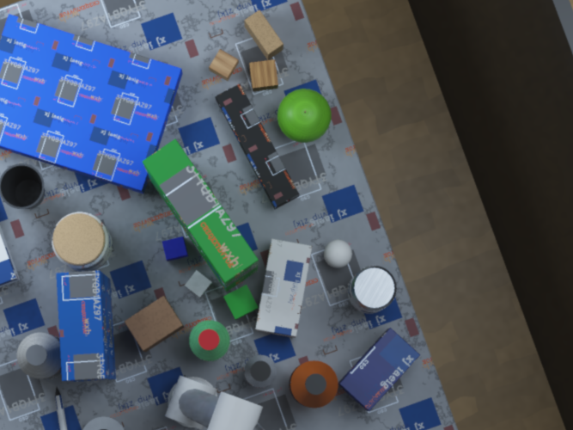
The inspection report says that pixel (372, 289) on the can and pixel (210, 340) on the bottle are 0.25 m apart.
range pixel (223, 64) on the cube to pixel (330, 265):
0.34 m.
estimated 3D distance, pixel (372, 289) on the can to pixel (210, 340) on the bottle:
0.25 m.
